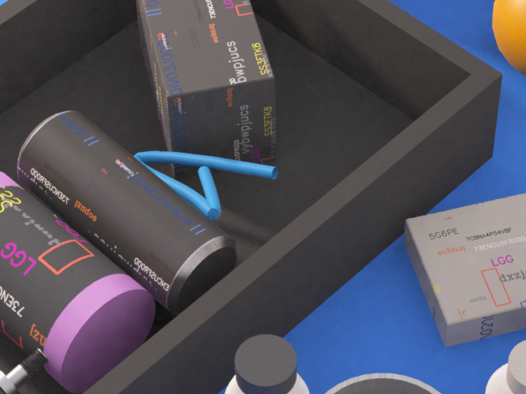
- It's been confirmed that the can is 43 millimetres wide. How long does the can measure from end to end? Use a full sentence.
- The span of the can along its longest direction is 113 millimetres.
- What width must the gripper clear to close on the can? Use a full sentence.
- The true width of the can is 43 millimetres.
